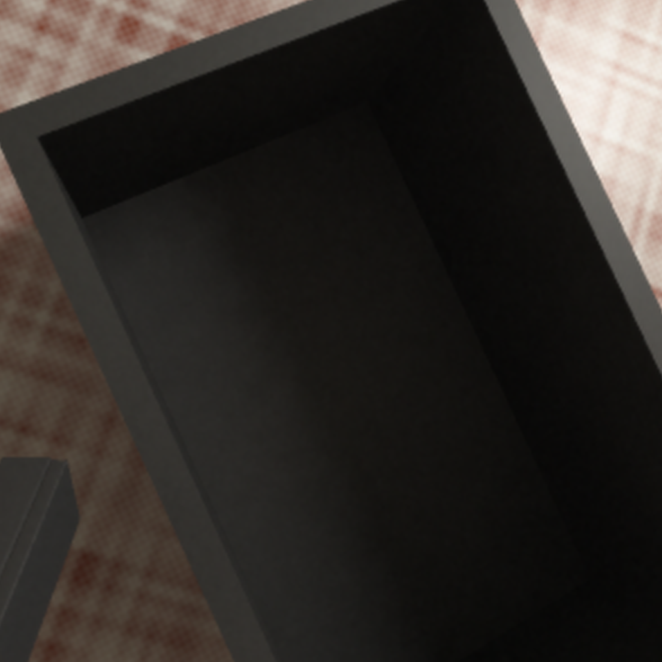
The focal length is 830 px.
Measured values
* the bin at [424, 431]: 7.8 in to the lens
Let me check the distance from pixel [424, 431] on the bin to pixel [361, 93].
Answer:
Around 3.1 in
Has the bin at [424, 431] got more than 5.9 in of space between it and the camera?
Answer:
Yep
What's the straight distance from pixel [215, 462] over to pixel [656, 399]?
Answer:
Around 3.8 in
